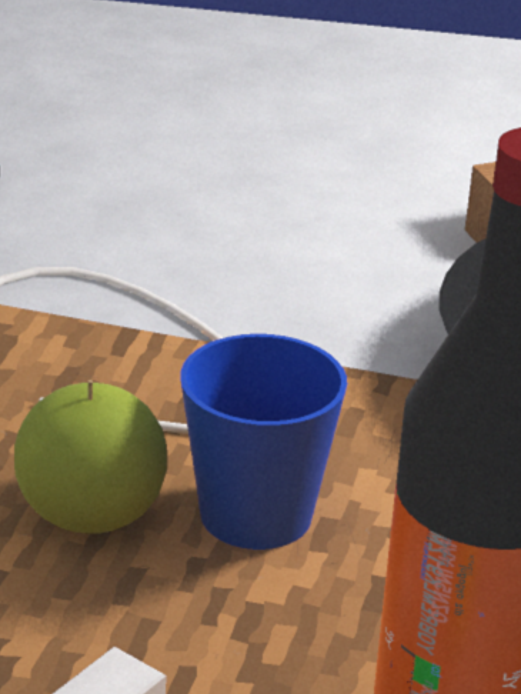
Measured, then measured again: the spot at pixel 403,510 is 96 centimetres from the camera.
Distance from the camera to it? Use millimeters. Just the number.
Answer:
960
